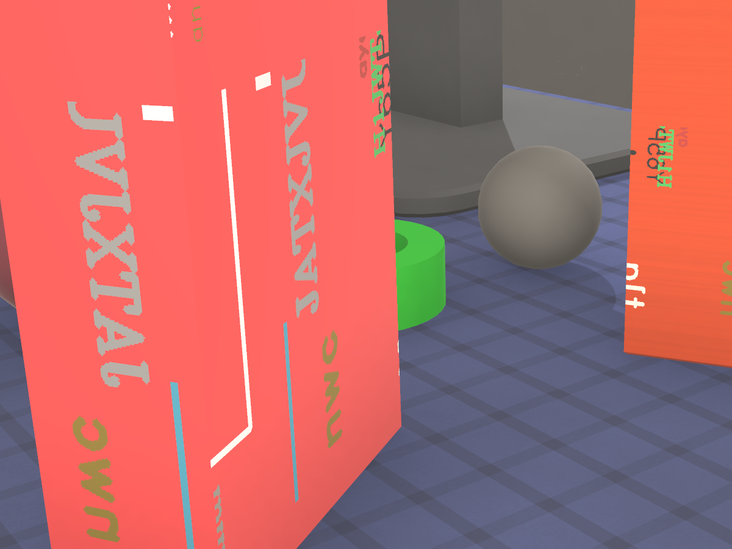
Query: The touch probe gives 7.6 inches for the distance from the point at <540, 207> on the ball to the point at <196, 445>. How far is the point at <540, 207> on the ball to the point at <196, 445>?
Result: 7.6 inches.
